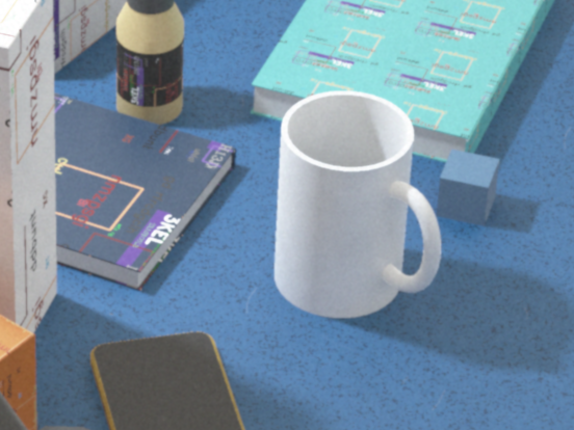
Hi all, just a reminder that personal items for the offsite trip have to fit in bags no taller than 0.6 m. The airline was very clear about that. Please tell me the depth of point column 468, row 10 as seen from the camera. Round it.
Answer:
Its depth is about 1.9 m.
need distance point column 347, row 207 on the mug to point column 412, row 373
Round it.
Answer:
Just about 0.1 m.
